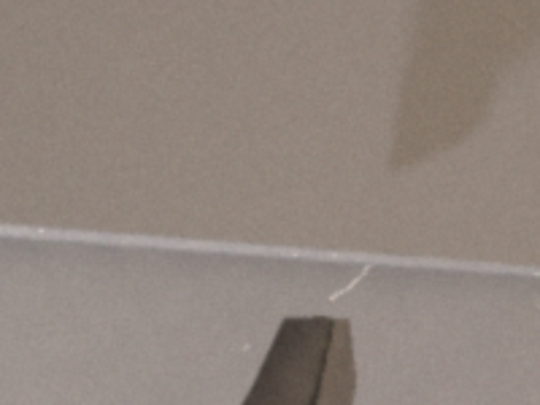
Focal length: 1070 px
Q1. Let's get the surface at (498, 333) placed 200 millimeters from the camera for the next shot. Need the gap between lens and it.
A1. 235 millimeters

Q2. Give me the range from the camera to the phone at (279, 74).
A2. 221 millimeters

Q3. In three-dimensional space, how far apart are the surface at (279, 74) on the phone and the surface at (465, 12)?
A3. 45 millimeters

